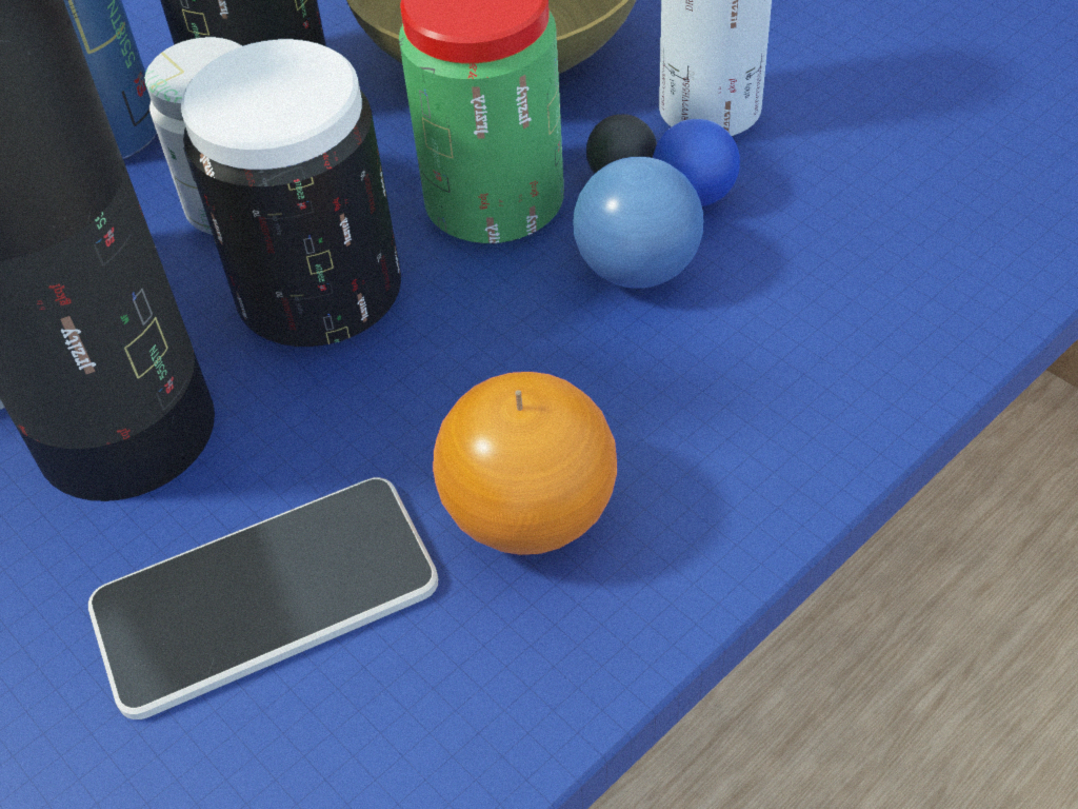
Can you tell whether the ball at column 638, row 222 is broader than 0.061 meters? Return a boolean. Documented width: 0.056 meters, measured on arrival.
False
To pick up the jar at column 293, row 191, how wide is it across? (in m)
0.074
